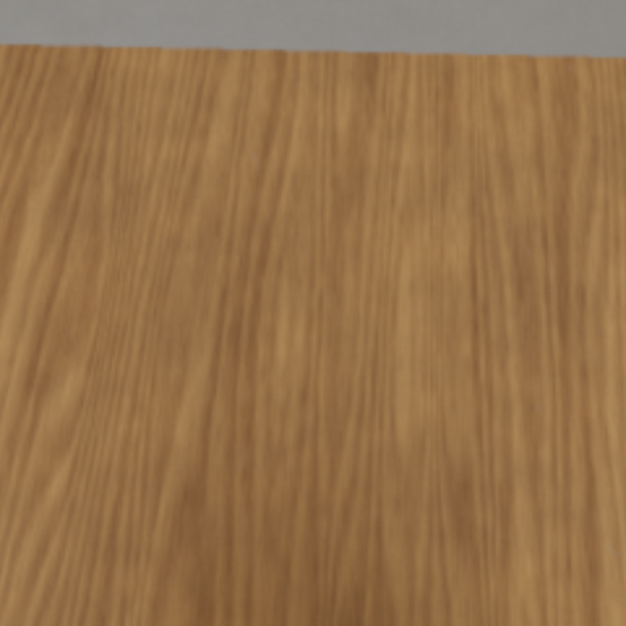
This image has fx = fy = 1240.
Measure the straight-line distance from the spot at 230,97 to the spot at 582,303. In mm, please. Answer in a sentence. Between the spot at 230,97 and the spot at 582,303, the distance is 197 millimeters.
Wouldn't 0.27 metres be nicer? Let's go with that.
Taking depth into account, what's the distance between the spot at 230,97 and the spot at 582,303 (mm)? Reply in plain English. Straight-line distance, the spot at 230,97 to the spot at 582,303: 197 millimeters.
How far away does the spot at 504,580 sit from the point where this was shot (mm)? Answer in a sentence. Seen from the camera, the spot at 504,580 lies at a depth of 470 millimeters.
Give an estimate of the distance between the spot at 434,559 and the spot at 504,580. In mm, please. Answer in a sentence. The vector from the spot at 434,559 to the spot at 504,580 has a length of 27 millimeters.
